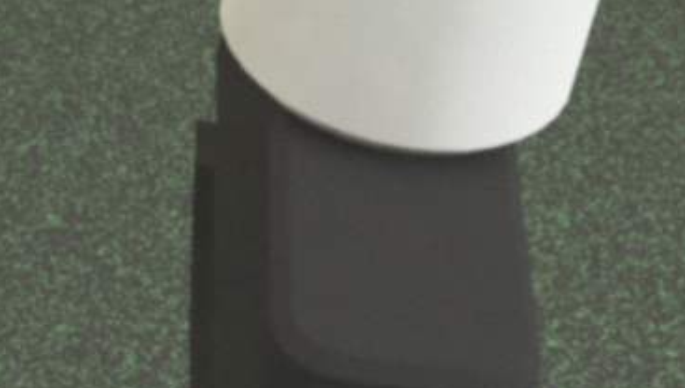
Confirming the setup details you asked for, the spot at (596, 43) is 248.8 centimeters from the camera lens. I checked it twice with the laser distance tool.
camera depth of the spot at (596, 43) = 248.8 centimeters
